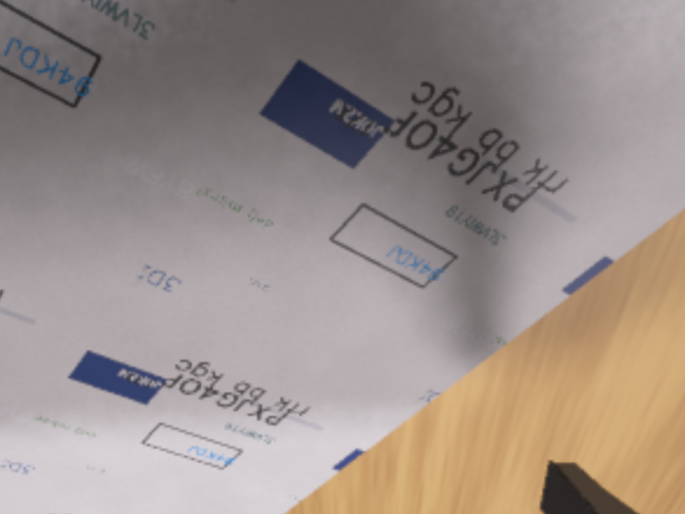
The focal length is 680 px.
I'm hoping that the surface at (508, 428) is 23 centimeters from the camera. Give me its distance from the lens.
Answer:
19.6 centimeters
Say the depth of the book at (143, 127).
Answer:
9.7 centimeters
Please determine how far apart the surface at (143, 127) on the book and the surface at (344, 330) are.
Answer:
5.6 centimeters
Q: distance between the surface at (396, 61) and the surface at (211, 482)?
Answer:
11 centimeters
